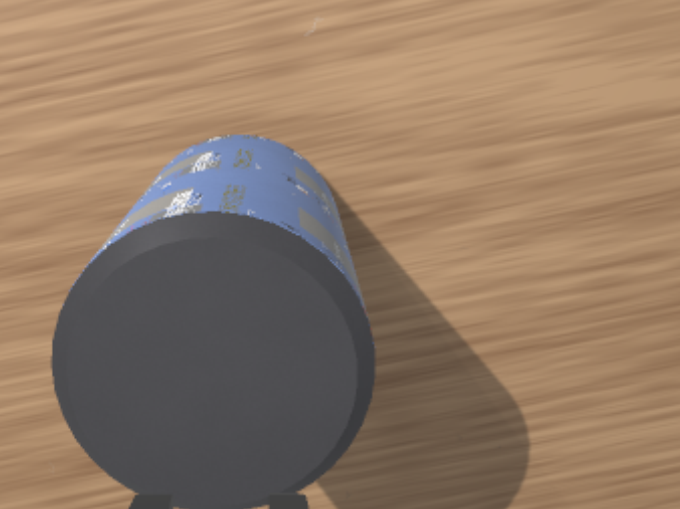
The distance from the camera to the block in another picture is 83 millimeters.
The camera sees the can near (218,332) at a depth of 167 millimeters.
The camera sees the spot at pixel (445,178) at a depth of 286 millimeters.
